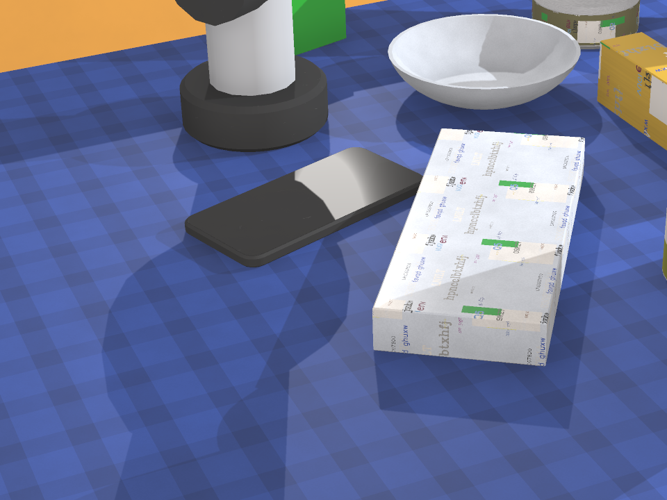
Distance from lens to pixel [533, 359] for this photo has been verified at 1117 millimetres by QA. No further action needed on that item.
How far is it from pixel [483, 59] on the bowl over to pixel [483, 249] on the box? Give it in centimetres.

I get 41.9 centimeters.

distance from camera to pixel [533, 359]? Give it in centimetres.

111.7 centimeters, going by the figure you gave.

